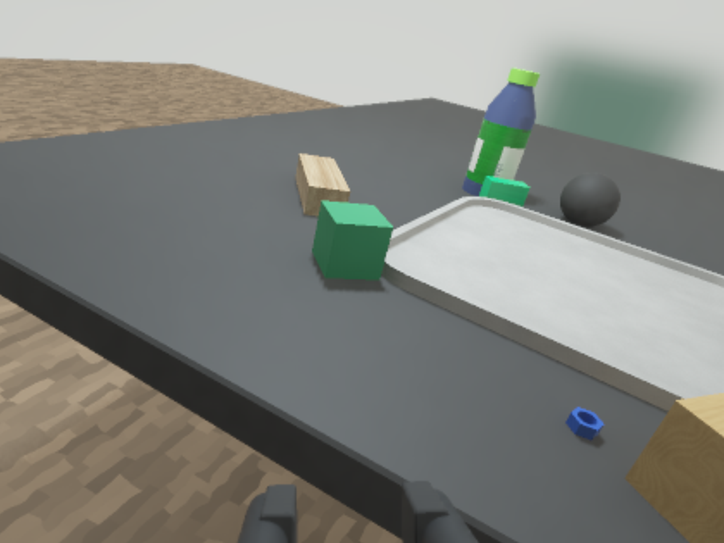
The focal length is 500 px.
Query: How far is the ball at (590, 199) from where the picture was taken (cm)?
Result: 52.4
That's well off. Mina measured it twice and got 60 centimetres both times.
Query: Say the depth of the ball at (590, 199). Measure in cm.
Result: 60
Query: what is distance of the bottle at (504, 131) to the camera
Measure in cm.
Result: 62.6
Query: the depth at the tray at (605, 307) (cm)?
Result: 42.2
